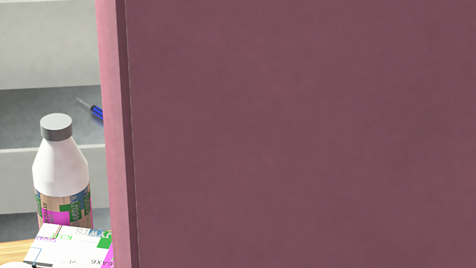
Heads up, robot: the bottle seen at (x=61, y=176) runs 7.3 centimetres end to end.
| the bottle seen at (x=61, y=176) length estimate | 7.3 centimetres |
